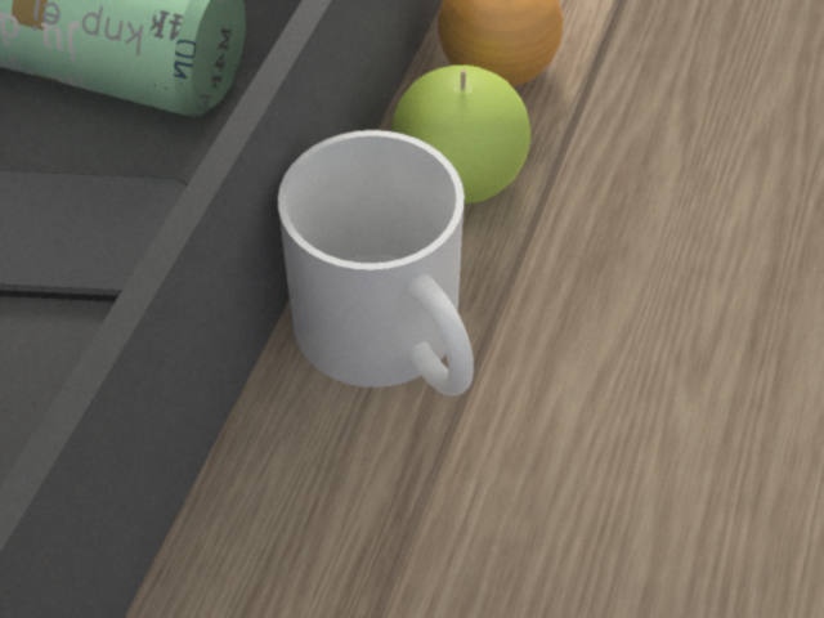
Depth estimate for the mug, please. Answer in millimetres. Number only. 573
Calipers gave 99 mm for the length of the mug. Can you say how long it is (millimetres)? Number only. 99
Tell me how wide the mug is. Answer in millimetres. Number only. 65
